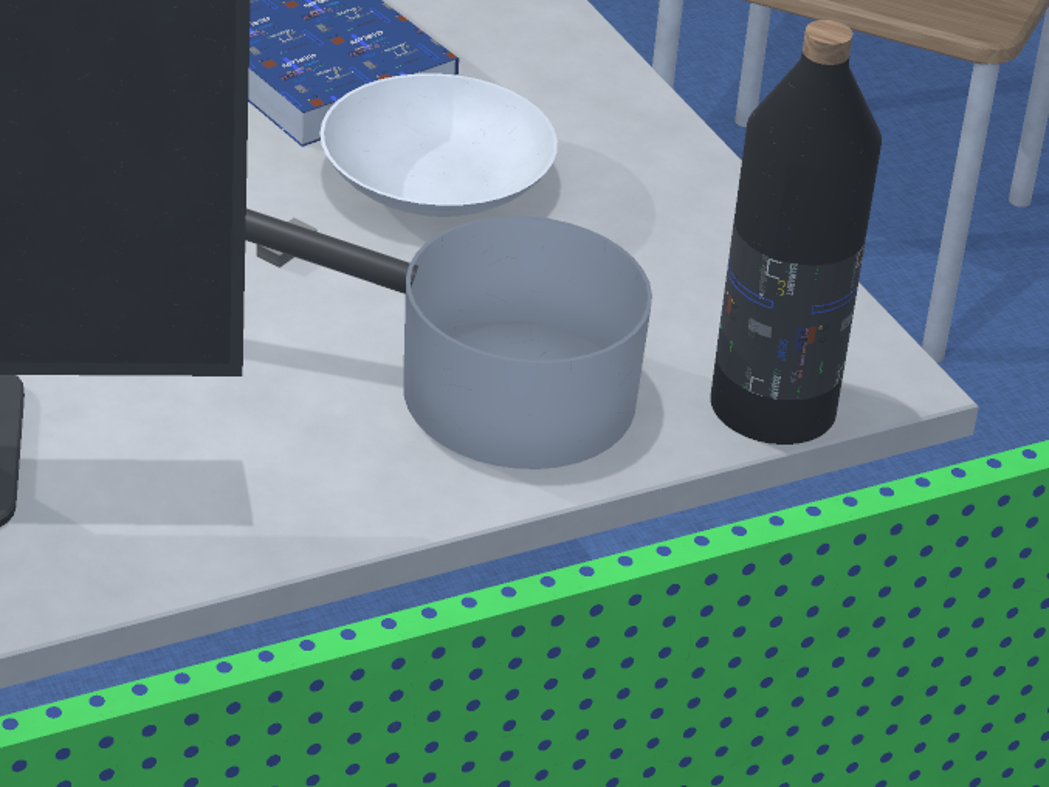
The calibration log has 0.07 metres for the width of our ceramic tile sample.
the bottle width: 0.08 metres
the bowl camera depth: 2.3 metres
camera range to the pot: 2.1 metres
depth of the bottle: 1.91 metres
